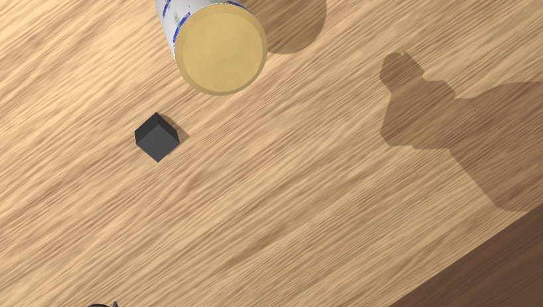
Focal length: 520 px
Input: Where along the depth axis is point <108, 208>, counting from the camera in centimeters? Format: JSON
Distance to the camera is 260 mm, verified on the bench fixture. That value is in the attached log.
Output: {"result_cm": 26}
